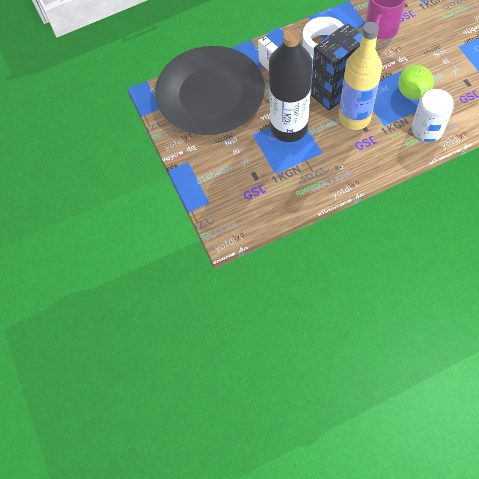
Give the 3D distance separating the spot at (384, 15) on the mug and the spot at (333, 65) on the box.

0.27 m

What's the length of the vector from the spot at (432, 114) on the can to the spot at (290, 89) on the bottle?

0.32 m

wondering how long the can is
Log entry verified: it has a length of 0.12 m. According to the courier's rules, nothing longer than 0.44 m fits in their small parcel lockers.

0.12 m

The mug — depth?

1.52 m

